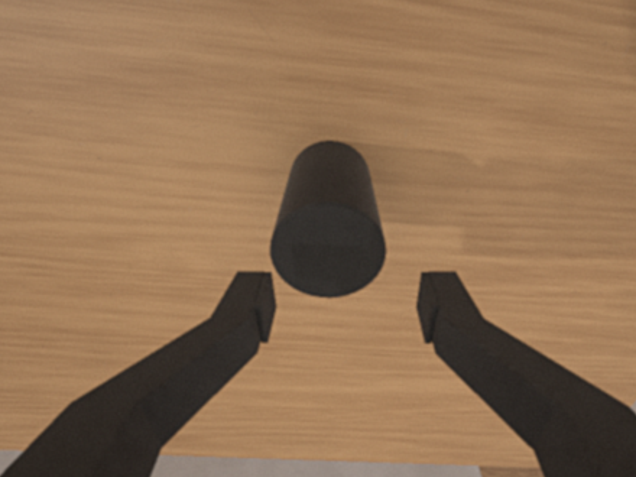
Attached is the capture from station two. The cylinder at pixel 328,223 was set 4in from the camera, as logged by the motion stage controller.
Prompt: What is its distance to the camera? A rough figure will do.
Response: 4in.

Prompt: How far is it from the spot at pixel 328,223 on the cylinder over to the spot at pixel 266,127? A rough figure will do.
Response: ~3in.

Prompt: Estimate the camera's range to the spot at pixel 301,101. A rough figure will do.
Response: ~6in.

